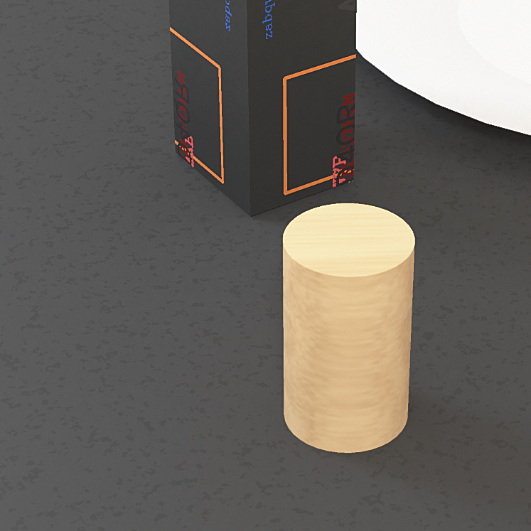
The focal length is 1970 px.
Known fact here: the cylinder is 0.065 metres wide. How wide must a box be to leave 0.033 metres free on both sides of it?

Going by the figure you gave, it's 0.131 metres.

